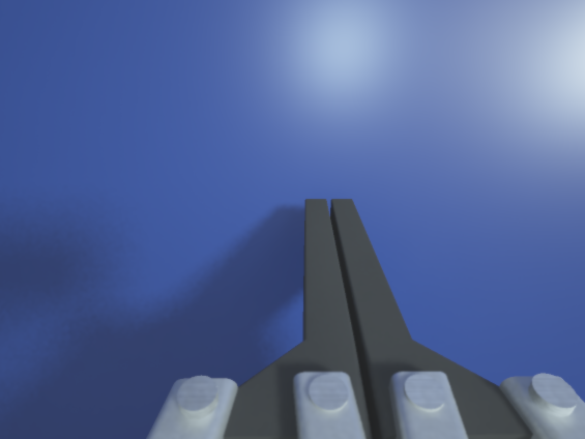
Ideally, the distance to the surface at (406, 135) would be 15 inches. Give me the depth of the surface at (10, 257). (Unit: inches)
4.6 inches.

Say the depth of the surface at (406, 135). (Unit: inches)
3.9 inches.

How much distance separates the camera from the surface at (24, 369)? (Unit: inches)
4.8 inches.

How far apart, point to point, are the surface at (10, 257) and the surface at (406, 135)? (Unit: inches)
4.9 inches.

